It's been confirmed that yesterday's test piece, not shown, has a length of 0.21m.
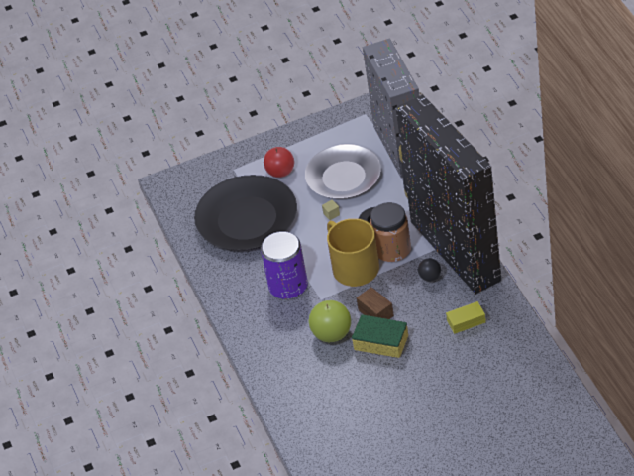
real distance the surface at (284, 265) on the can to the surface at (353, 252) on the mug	0.13m
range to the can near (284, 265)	3.88m
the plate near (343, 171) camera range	4.16m
